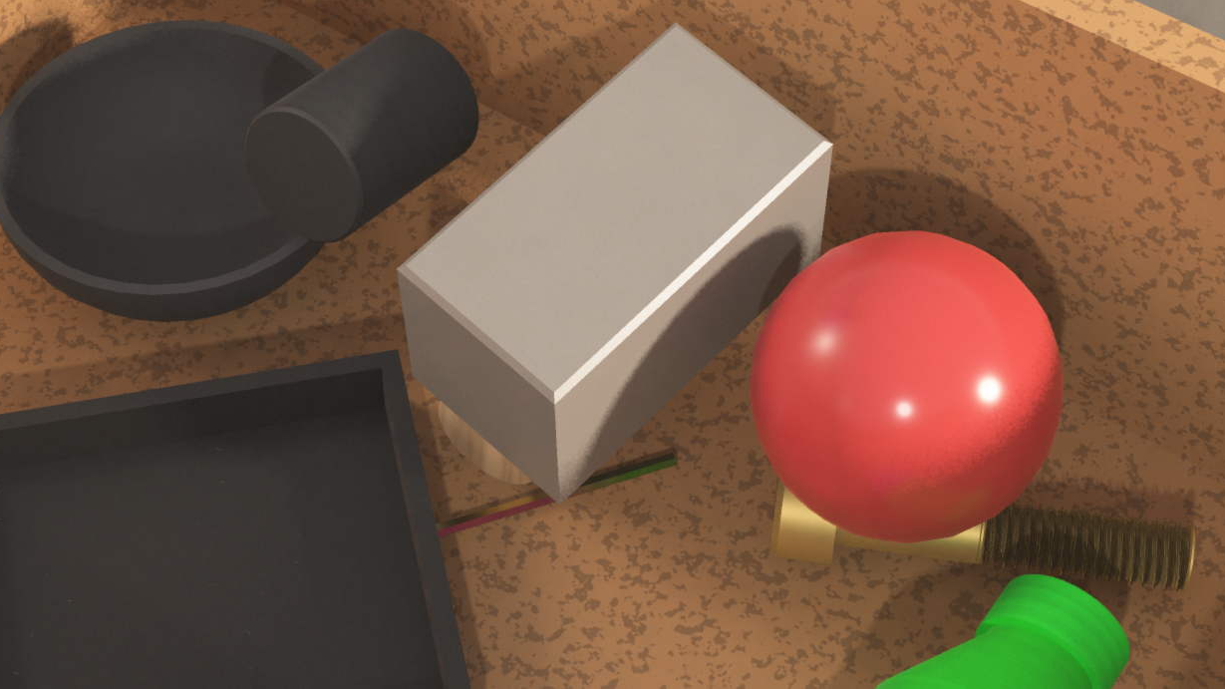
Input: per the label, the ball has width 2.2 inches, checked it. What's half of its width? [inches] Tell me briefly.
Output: It works out to 1.1 inches.
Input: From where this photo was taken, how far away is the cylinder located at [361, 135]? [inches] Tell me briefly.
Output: The camera sees the cylinder located at [361, 135] at a depth of 21 inches.
